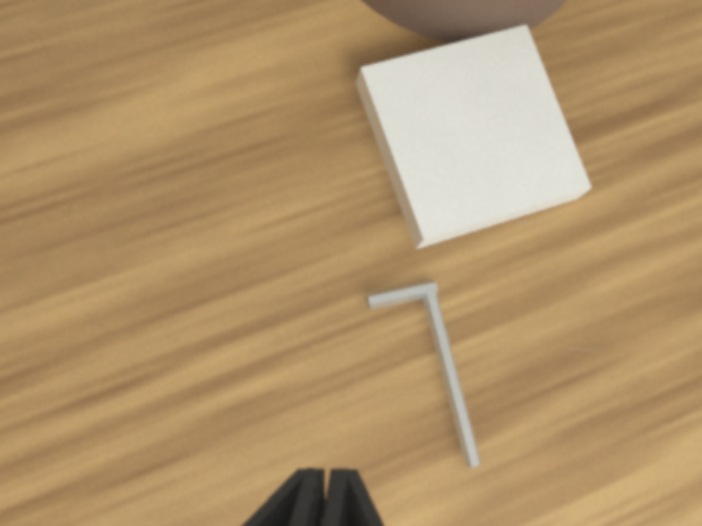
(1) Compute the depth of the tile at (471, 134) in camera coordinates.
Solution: 24.4 centimeters
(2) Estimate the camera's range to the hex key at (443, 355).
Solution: 23.6 centimeters
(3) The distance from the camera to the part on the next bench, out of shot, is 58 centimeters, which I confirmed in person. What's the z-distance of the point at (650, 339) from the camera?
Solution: 24.8 centimeters
